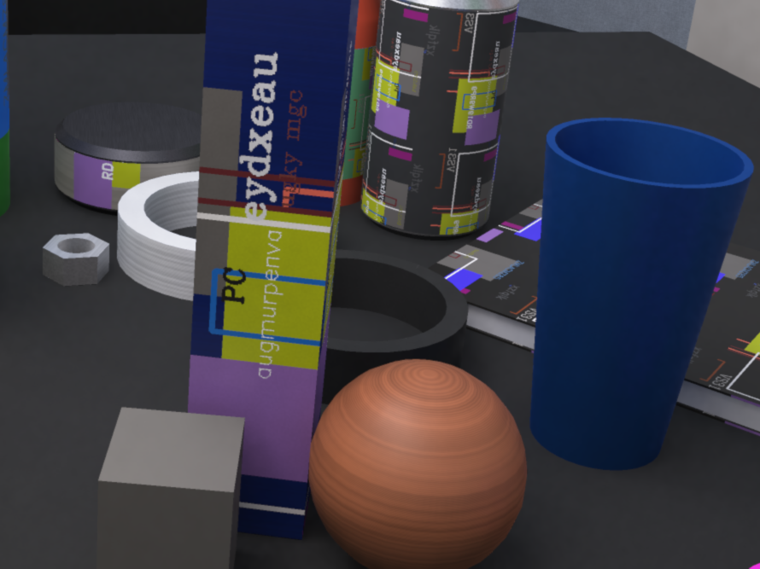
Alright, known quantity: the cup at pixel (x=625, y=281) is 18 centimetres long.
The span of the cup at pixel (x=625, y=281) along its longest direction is 18 centimetres.
